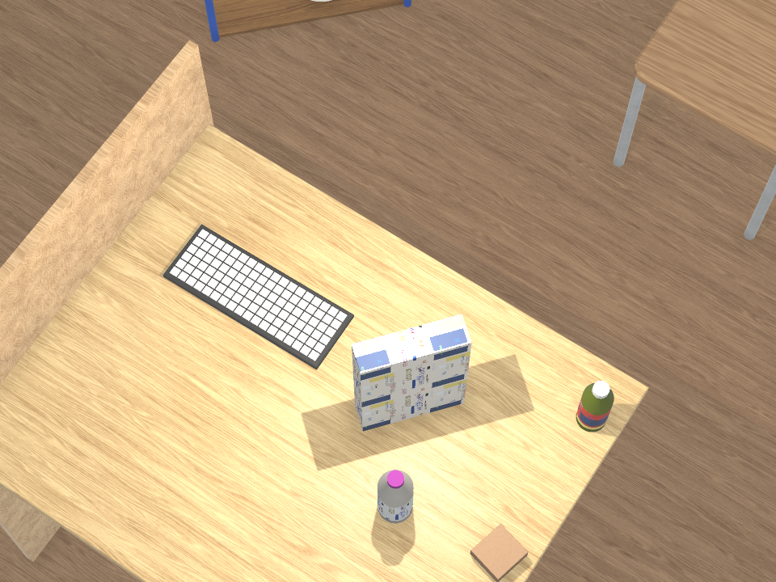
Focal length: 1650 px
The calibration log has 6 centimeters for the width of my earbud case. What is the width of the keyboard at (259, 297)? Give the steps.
Distance from the camera ≈ 318.8 cm
Edges: (241, 323), (275, 268)
Size in the image = √((275 − 241)² + (323 − 268)²) = 65 px
Physical size = distance from the camera × size in the image / focal length = 318.8 × 65 / 1650 = 12.6 cm
